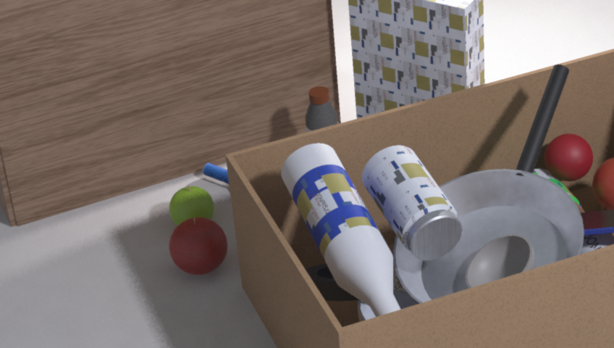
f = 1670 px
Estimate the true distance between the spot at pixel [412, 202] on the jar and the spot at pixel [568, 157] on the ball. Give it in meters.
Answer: 0.3 m
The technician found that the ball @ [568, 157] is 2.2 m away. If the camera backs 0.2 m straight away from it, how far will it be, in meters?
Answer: 2.4 m
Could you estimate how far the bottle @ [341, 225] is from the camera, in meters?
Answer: 1.9 m
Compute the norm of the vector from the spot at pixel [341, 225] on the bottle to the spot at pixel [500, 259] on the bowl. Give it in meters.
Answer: 0.2 m
